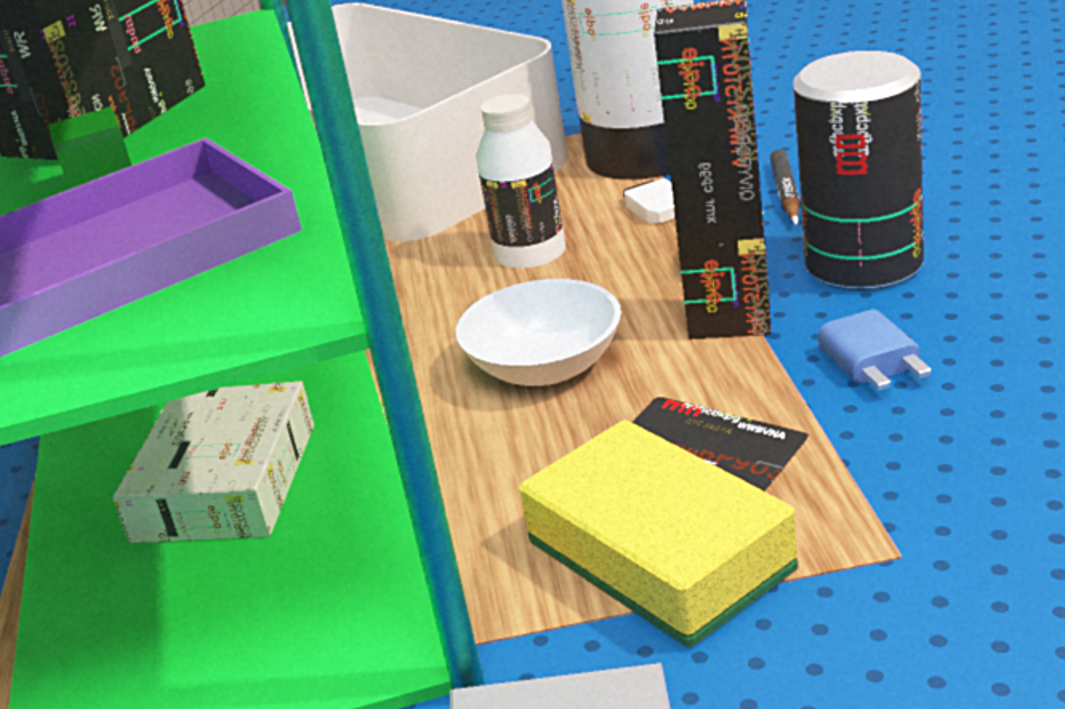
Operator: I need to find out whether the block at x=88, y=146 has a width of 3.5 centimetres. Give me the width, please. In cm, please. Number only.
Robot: 3.1
